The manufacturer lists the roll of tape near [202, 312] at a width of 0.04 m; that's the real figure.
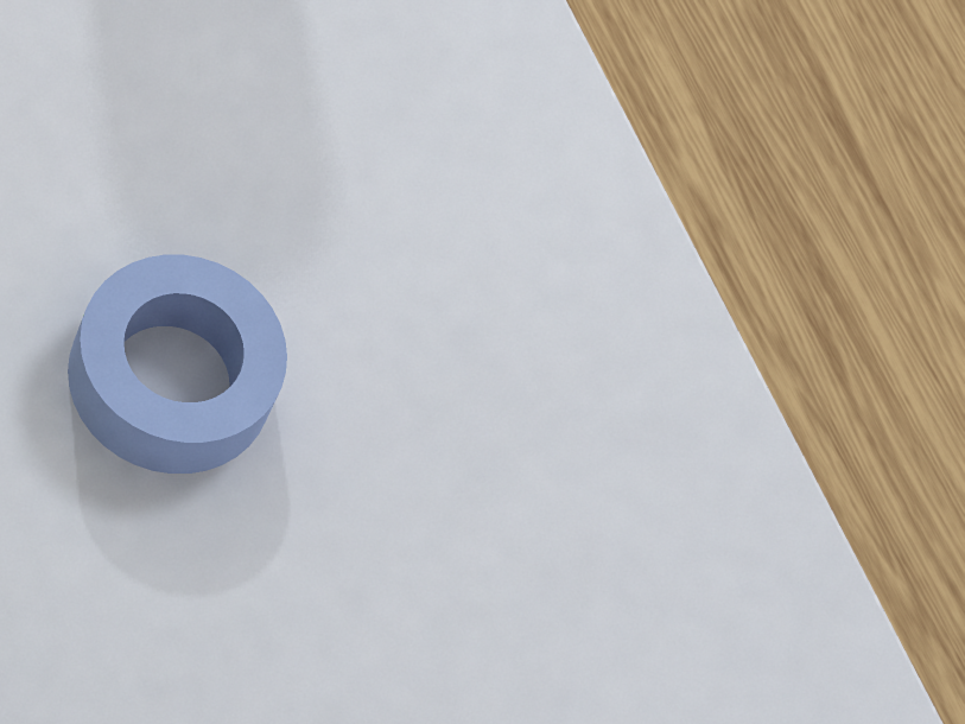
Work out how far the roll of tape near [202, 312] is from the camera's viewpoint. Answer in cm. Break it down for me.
True span = 4.0 cm (from the question)
Endpoints: (83, 317), (270, 410)
Span in pixels = √((270 - 83)² + (410 - 317)²) = 209 px
Focal length ≈ 4830 px
Distance from the camera = focal length · true span / span in pixels = 4830 · 4.0 / 209 = 92.4 cm
